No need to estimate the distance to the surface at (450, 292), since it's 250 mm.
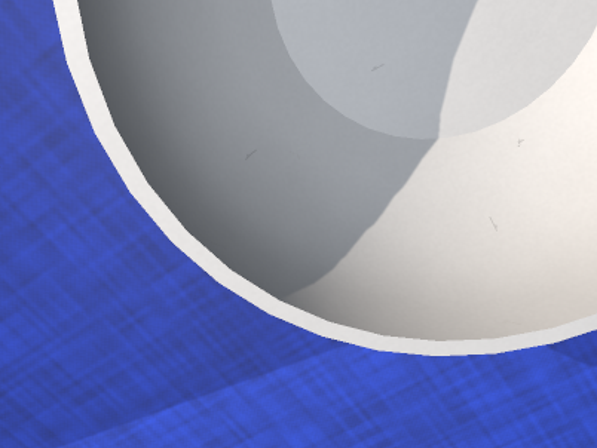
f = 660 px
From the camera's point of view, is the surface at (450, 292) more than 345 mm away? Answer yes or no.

no

